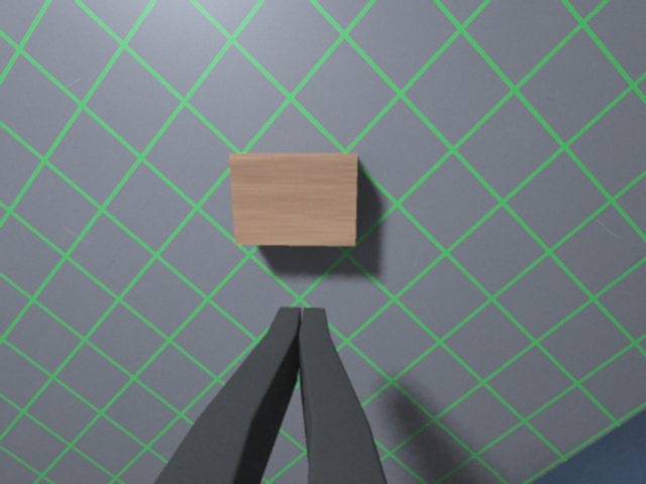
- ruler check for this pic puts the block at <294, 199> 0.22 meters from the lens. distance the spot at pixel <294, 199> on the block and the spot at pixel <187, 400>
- approximately 0.218 meters
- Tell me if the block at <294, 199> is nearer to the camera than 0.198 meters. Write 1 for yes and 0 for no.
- 0
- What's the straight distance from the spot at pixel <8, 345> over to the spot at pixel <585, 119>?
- approximately 0.496 meters
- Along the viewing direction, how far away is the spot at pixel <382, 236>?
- approximately 0.258 meters
